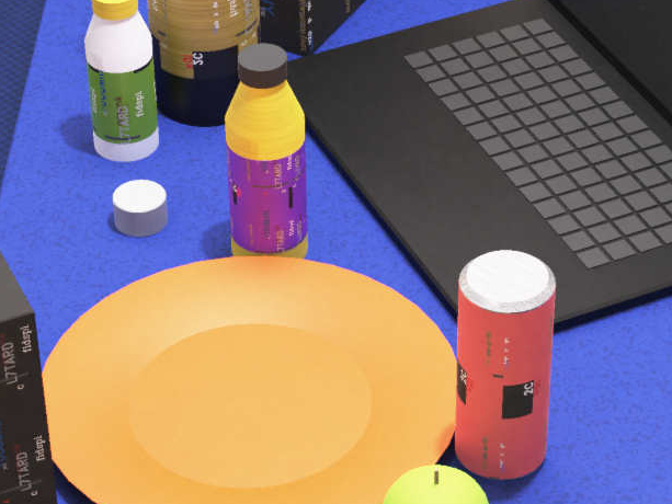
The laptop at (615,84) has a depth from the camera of 1.69 m.
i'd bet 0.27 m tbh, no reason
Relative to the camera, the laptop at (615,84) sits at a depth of 1.69 m.
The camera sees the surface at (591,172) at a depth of 1.61 m.
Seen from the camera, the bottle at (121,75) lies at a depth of 1.6 m.
